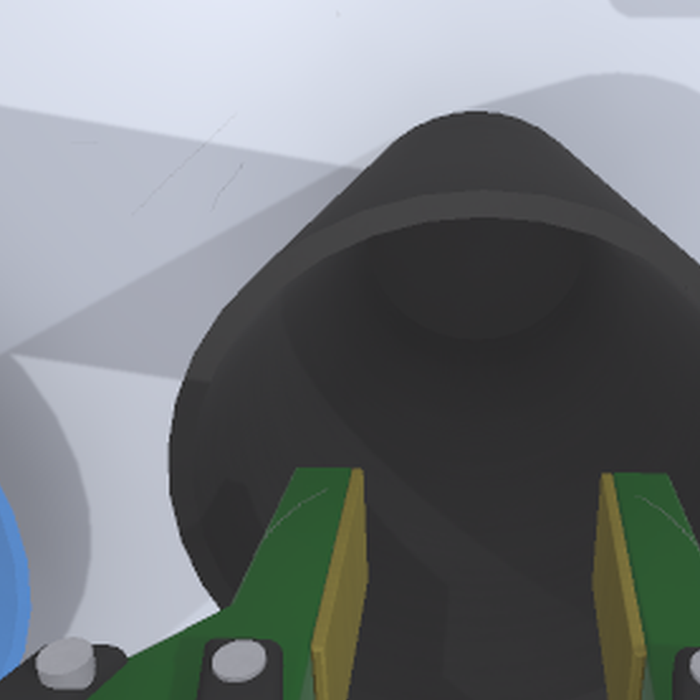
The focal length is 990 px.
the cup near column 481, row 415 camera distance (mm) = 197
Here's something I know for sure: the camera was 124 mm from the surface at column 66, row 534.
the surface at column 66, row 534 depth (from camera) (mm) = 124
